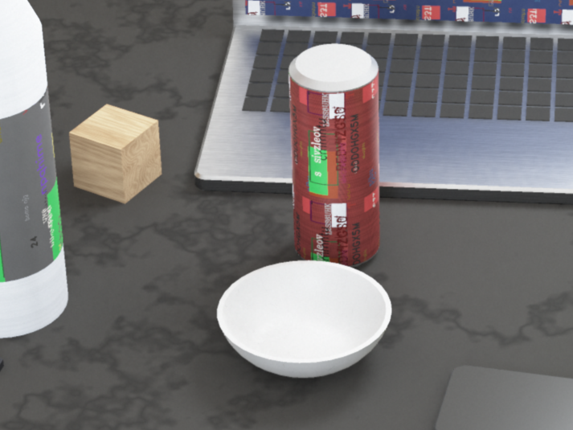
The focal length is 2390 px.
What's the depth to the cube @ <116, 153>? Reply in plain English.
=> The cube @ <116, 153> sits 1.52 m from the camera.
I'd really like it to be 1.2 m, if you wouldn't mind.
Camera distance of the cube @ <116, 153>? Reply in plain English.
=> Measured from the camera, the cube @ <116, 153> is 1.52 m away.
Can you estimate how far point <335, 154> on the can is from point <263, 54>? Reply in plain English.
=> The straight-line distance between point <335, 154> on the can and point <263, 54> is 0.27 m.
